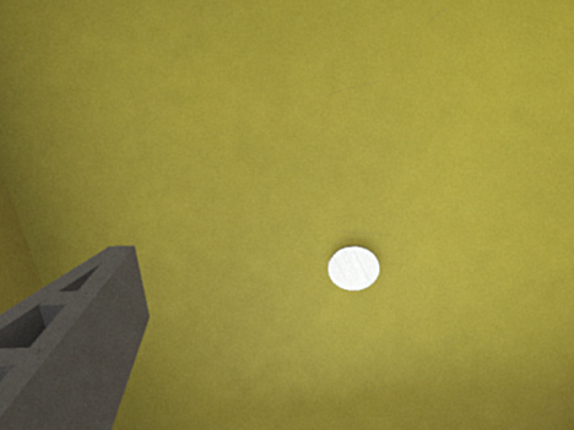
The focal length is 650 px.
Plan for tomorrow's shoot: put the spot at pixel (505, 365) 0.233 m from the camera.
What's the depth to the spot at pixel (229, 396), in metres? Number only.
0.301
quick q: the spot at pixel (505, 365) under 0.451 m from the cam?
yes
